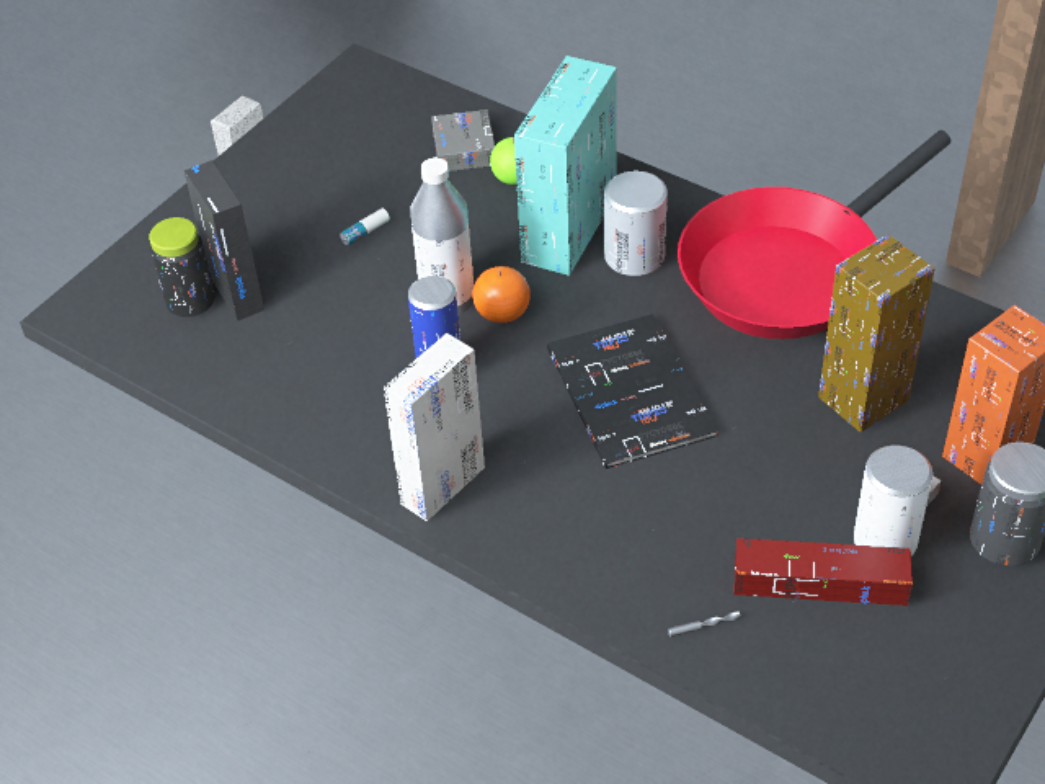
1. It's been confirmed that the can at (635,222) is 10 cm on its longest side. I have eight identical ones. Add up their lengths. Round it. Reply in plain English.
Going by the figure you gave, it's 80 cm.
